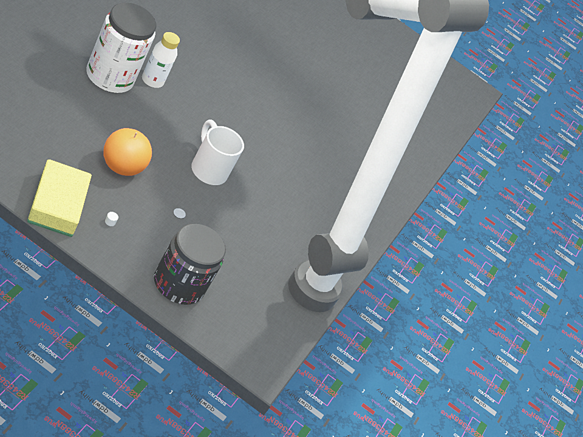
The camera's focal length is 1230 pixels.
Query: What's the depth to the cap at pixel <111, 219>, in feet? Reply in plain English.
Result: Somewhere near 6.4 feet.
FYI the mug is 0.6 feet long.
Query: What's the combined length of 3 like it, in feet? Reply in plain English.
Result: Going by the figure you gave, it's 1.8 feet.
